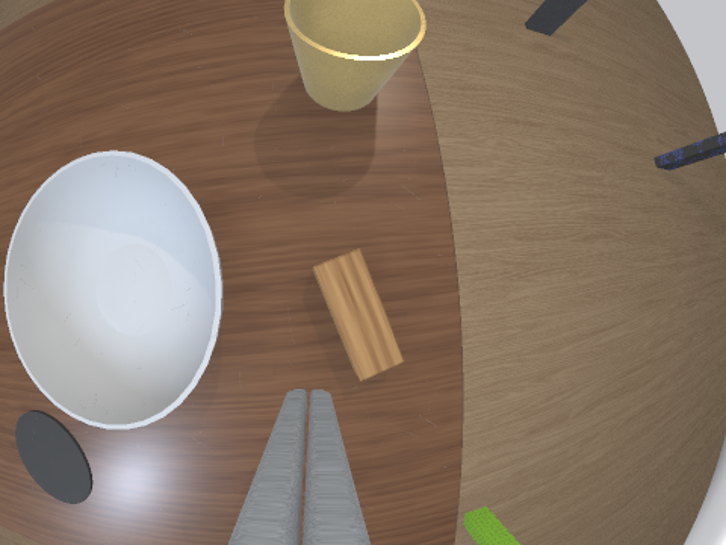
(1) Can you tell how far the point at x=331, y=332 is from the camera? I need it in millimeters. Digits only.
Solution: 219
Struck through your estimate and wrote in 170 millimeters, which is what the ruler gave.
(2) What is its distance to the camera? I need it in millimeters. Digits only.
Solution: 170
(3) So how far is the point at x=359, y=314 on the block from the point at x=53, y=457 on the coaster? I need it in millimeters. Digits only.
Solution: 230
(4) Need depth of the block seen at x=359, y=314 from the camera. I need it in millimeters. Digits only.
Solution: 151
